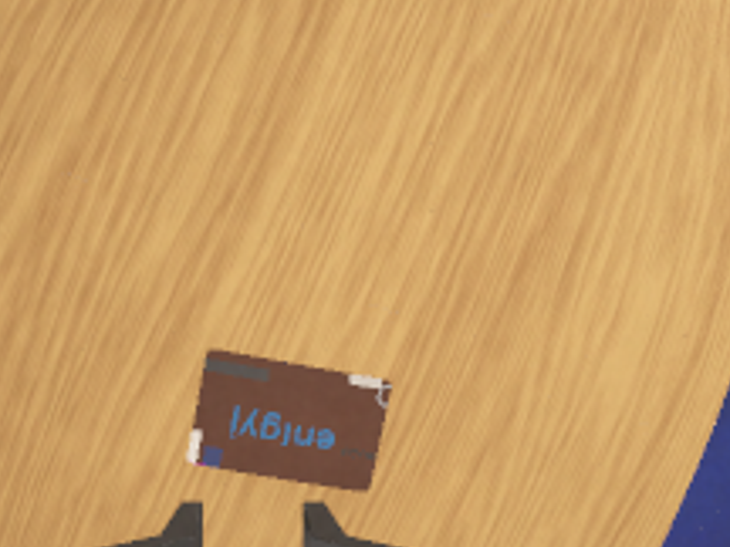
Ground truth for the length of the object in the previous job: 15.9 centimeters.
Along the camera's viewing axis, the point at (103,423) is 31.2 centimeters out.
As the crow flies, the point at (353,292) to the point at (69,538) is 17.7 centimeters.
